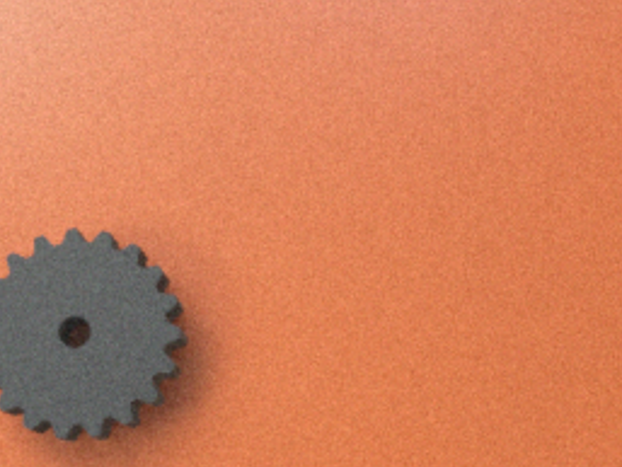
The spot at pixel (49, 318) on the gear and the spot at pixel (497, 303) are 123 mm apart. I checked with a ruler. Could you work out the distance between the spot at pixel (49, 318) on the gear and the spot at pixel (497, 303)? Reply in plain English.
Straight-line distance, the spot at pixel (49, 318) on the gear to the spot at pixel (497, 303): 123 mm.
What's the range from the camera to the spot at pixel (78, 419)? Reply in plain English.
The distance from the camera to the spot at pixel (78, 419) is 319 mm.
